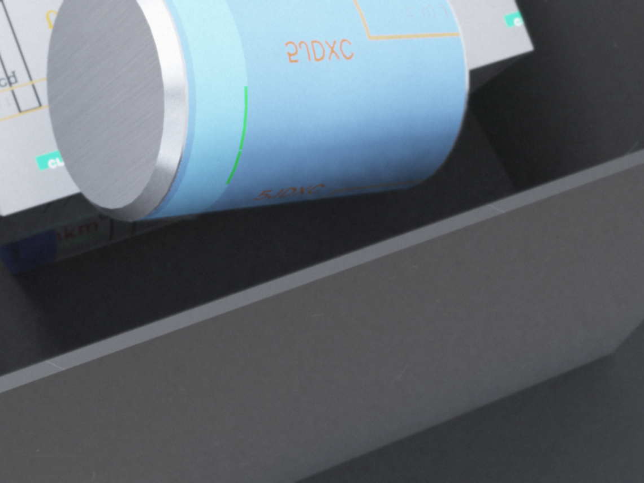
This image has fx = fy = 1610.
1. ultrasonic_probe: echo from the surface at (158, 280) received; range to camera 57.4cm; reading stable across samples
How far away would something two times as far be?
114.8cm
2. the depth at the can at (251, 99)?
around 38.2cm
